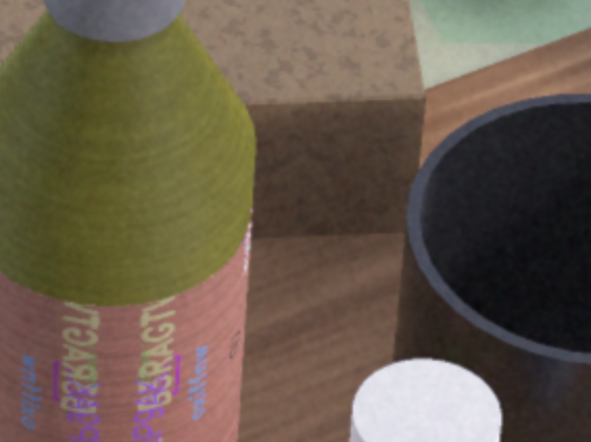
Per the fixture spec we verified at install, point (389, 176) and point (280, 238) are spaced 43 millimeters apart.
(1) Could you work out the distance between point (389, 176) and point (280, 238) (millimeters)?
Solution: 43 millimeters
